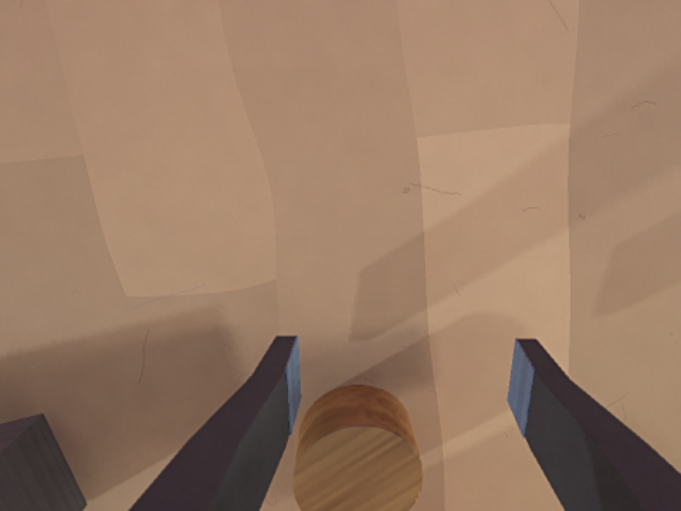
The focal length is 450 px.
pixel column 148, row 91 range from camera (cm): 14
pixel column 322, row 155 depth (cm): 14
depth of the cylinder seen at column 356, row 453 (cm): 14
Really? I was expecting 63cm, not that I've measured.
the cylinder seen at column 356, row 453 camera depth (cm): 14
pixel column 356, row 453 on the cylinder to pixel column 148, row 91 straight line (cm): 13
